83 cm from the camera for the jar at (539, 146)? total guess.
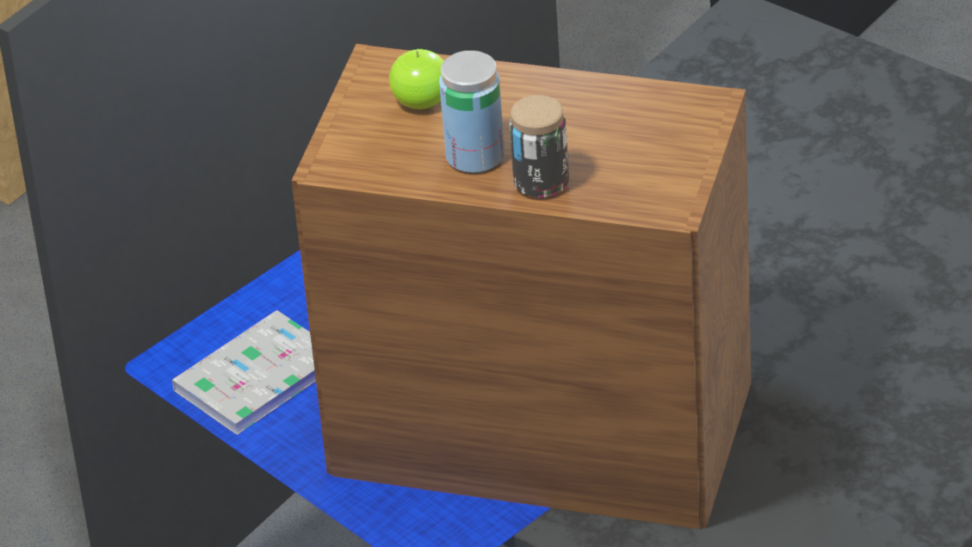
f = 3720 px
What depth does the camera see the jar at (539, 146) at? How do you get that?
Actual span ≈ 12.6 cm
Endpoints: (536, 95), (542, 197)
Span in the image = sqrt((542 - 536)^2 + (197 - 95)^2) = 102 px
Depth = focal length * actual span / span in the image = 3720 * 12.6 / 102 = 459.5 cm
